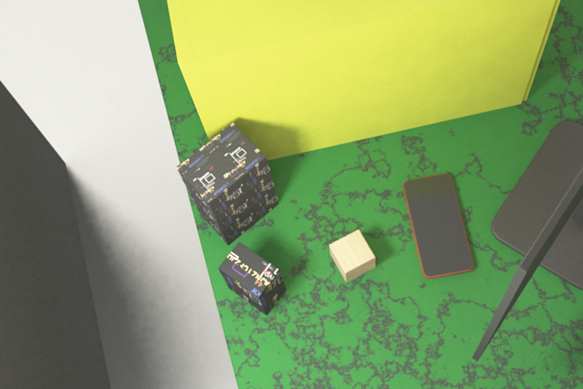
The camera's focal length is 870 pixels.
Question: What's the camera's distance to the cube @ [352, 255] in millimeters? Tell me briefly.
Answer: The cube @ [352, 255] sits about 1192 mm away.

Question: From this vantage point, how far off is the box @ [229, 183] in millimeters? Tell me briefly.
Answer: Around 1116 mm.

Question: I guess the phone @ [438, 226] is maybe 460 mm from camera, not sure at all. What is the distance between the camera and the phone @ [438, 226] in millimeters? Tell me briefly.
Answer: Estimated at 1238 mm.

